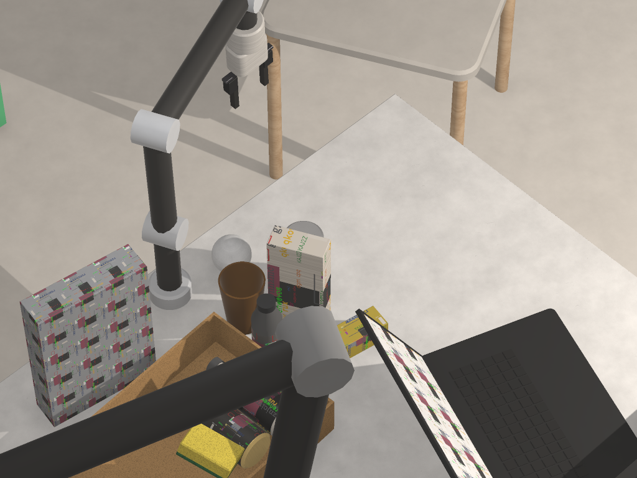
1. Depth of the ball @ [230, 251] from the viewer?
approx. 3.9 m
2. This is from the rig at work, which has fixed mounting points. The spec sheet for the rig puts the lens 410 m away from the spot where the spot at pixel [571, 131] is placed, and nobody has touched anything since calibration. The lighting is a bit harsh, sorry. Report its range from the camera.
410 m can't be right. It looks like about 5.02 m.
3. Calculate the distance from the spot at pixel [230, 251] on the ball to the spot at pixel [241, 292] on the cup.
approx. 0.08 m
